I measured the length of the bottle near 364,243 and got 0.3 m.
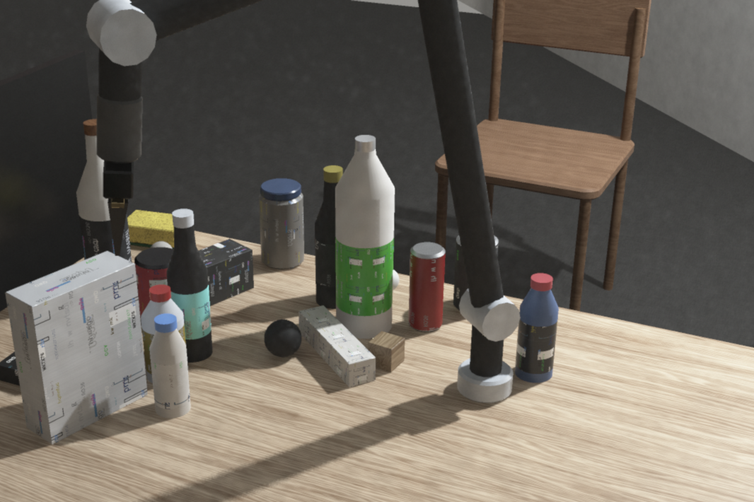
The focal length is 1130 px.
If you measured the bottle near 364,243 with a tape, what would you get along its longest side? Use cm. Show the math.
Physical size = 30.0 cm (given)
So the length is 30.0 cm.
